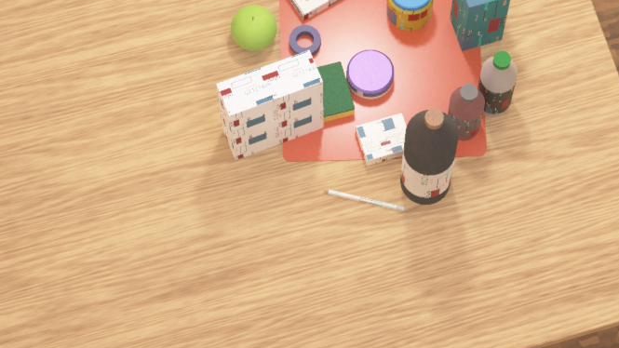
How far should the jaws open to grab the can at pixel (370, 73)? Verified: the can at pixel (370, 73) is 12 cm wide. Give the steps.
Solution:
True size = 12.0 cm (as stated)
No estimate is needed, so the answer is 12.0 cm.
